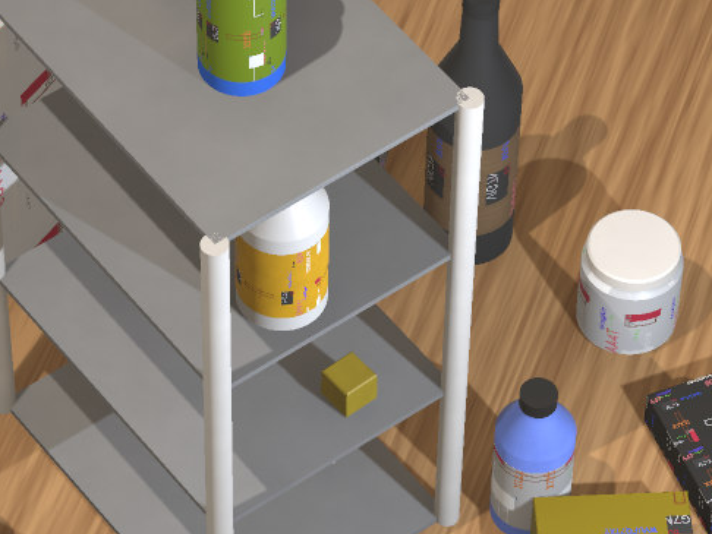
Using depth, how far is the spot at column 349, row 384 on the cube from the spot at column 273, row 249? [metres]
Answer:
0.25 meters.
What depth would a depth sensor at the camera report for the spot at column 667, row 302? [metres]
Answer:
3.45 meters.
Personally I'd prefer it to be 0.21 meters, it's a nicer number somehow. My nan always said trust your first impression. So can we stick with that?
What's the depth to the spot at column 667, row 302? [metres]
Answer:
3.45 meters.
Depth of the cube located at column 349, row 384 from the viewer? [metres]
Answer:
3.21 meters.
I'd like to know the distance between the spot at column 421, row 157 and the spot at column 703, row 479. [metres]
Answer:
0.42 meters.
